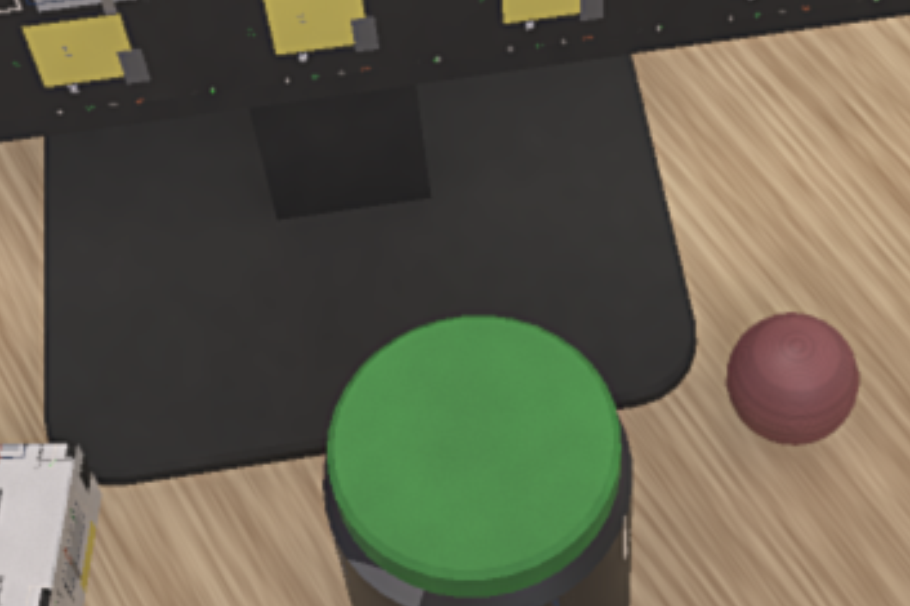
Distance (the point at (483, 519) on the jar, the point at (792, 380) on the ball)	139 mm.
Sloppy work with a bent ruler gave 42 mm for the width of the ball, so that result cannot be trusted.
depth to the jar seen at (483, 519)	493 mm.
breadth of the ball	41 mm.
